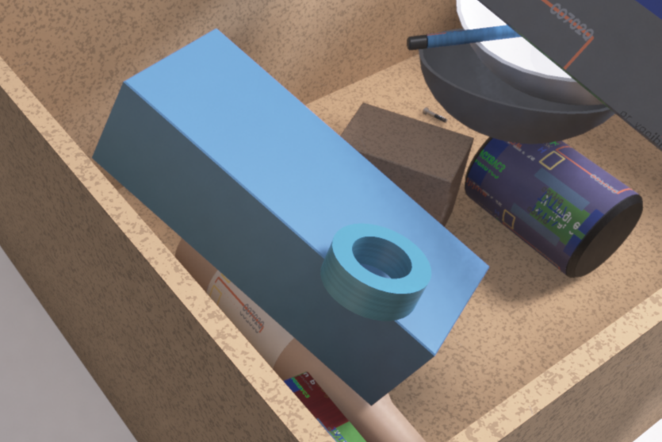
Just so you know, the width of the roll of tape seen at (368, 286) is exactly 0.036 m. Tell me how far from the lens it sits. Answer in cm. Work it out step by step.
Real size = 3.6 cm (given)
Edge pixels: (329, 249), (421, 295)
Size in the image = √((421 − 329)² + (295 − 249)²) = 103 px
Focal length ≈ 790 px
Depth = focal length × real size ÷ size in the image = 790 × 3.6 ÷ 103 = 27.6 cm
